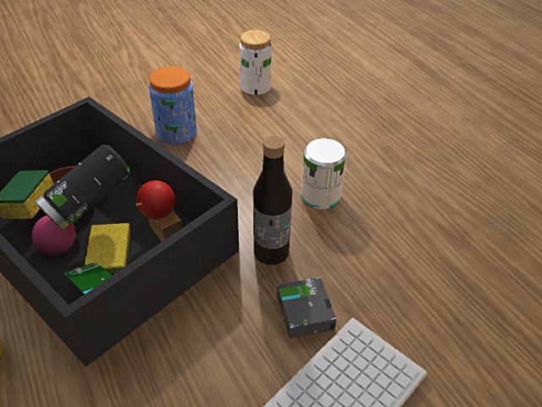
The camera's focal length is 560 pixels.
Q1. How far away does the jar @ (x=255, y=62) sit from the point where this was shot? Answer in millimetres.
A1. about 1220 mm

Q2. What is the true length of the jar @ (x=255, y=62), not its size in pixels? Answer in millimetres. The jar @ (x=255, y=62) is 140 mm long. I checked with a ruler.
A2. 140 mm

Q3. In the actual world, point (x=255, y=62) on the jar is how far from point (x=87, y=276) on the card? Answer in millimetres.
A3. about 612 mm

